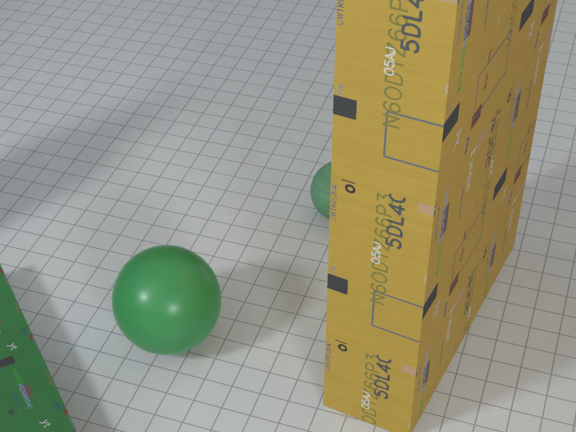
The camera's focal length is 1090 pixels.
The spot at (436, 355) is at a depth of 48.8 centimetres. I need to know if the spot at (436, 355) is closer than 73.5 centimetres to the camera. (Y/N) Y
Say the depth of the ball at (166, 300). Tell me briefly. The ball at (166, 300) is at a depth of 49.2 centimetres.
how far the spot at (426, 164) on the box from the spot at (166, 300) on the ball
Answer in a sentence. The segment joining the spot at (426, 164) on the box and the spot at (166, 300) on the ball has a length of 15.4 centimetres.
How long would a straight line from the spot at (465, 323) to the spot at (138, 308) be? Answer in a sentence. A string stretched from the spot at (465, 323) to the spot at (138, 308) would measure 15.6 centimetres.
